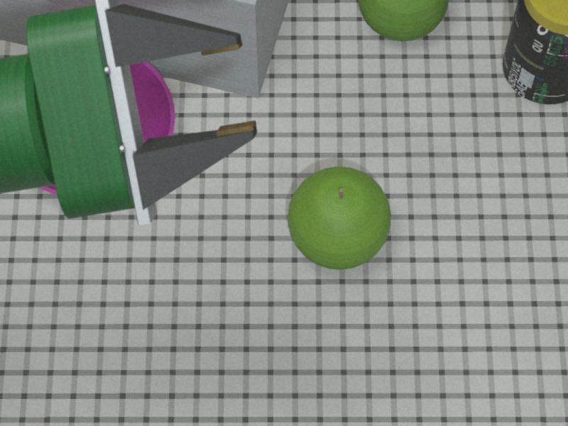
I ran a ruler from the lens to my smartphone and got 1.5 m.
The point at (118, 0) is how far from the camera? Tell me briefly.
Roughly 0.963 m from the viewpoint.
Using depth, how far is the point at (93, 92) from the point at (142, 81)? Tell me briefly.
Close to 0.405 m.
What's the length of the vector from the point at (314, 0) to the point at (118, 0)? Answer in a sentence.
It's about 0.169 m.
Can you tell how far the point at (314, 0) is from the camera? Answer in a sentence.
The point at (314, 0) sits about 1.068 m away.
